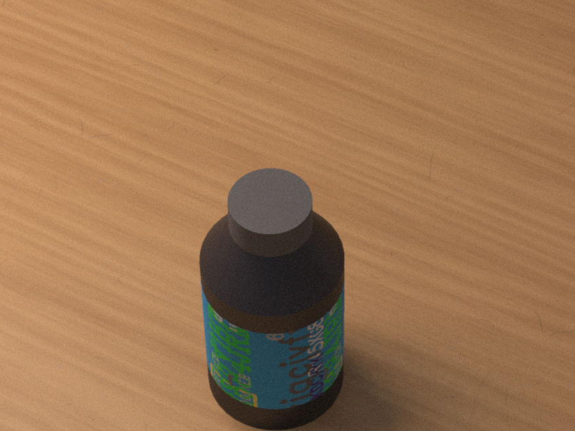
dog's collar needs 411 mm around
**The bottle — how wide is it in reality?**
~52 mm

